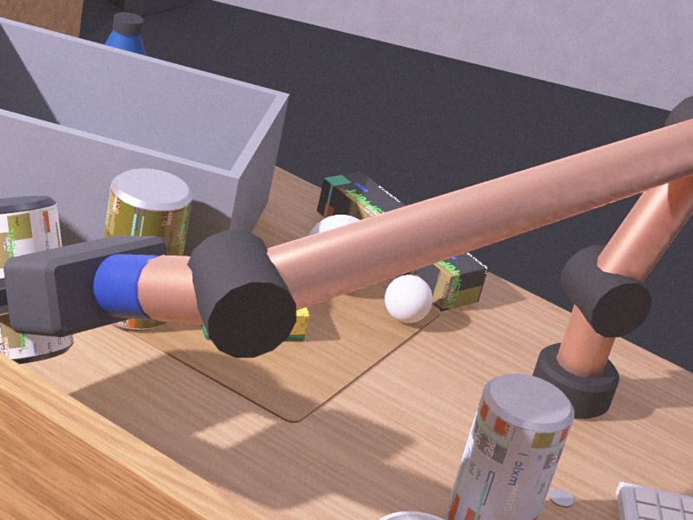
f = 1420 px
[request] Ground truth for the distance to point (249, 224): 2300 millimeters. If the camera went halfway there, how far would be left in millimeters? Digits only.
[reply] 1150
